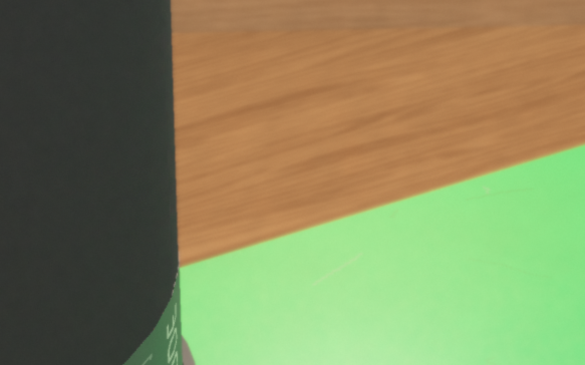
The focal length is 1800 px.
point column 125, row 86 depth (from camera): 21.7 cm
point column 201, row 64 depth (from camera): 244.4 cm
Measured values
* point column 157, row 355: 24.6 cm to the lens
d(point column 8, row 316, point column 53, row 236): 1.1 cm
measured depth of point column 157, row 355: 24.6 cm
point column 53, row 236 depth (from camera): 21.5 cm
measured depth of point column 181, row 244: 209.2 cm
